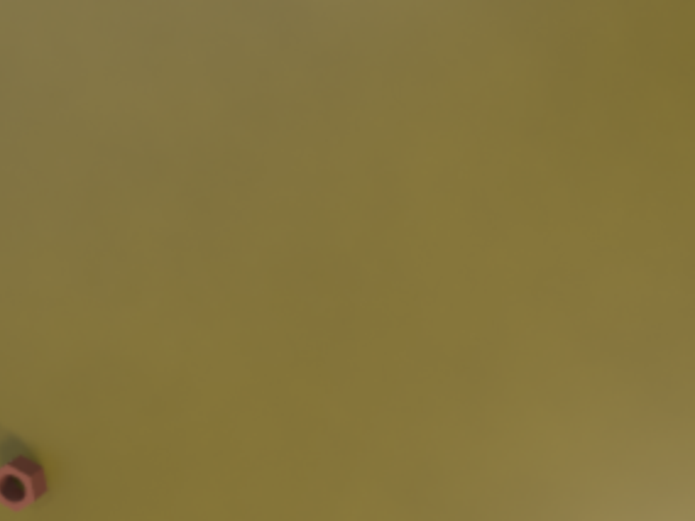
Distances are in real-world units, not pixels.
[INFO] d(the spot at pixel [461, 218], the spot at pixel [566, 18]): 5.3cm
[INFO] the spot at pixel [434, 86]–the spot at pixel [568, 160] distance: 3.6cm
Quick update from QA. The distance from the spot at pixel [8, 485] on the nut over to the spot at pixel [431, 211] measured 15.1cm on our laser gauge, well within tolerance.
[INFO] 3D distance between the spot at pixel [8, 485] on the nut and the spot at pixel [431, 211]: 15.1cm
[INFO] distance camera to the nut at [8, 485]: 32.9cm
